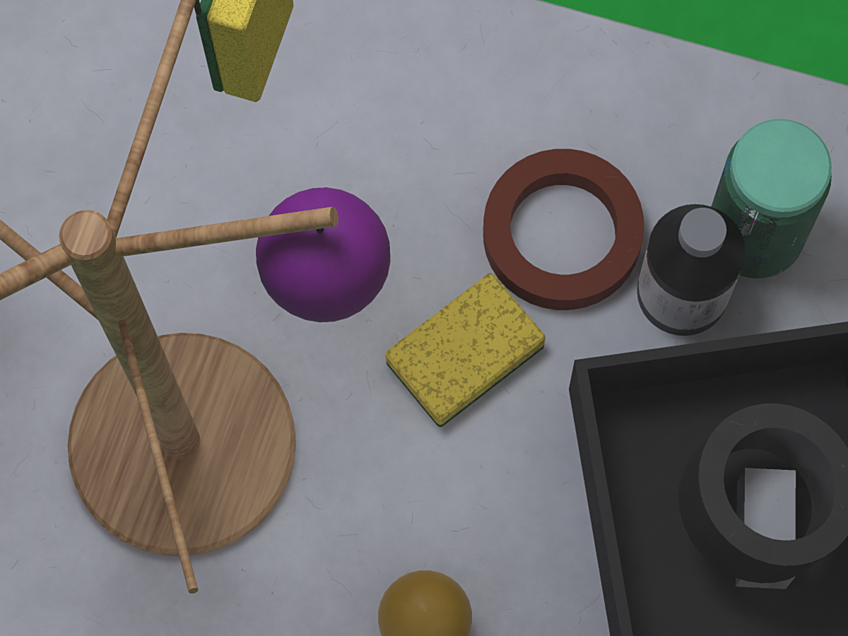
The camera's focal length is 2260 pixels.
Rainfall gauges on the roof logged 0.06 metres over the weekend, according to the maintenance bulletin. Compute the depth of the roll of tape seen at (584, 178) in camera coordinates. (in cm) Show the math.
True span ≈ 11.3 cm
Opposite edges: (483, 229), (644, 229)
Span in the image = 644 − 483 = 161 px
Distance from the camera = focal length × true span / span in the image = 2260 × 11.3 / 161 = 158.6 cm
